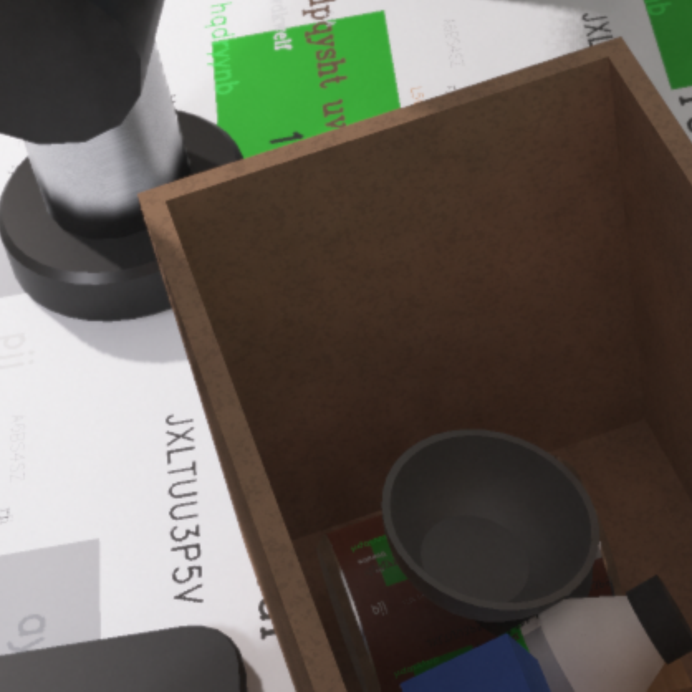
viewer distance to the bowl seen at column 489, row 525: 0.87 meters
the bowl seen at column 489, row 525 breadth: 0.08 meters
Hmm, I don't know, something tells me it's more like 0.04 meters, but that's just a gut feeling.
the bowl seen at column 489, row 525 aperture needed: 0.08 meters
